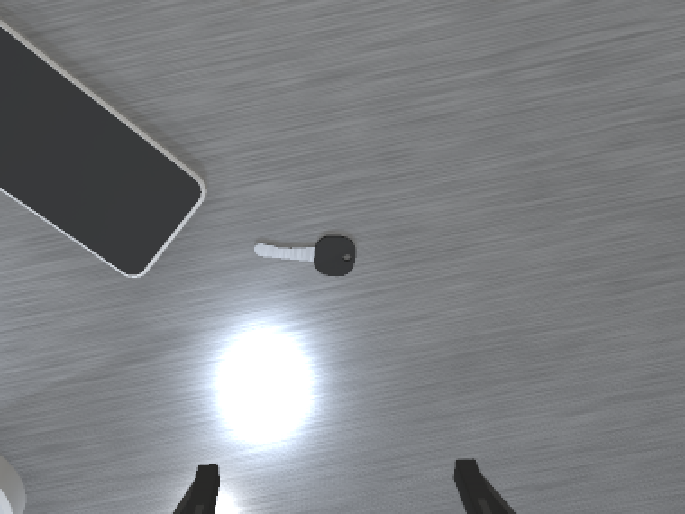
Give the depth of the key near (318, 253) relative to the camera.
Approximately 279 mm

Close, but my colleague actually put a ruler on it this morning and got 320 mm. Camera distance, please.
320 mm

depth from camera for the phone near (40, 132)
Approximately 275 mm

